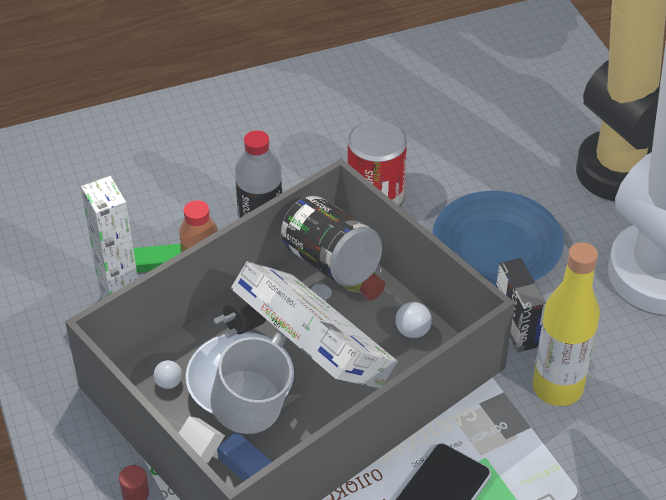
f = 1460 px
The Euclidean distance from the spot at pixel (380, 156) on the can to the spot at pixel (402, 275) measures 0.15 m.
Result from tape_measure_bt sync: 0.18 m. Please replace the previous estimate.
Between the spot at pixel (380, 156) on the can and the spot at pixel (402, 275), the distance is 0.18 m.
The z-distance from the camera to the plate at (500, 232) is 2.24 m.
